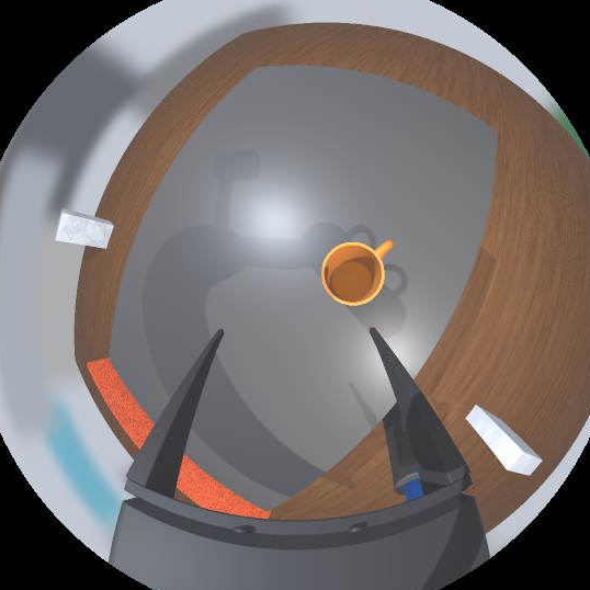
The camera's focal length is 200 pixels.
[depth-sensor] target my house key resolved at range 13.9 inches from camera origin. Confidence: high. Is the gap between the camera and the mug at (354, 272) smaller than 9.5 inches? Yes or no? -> No
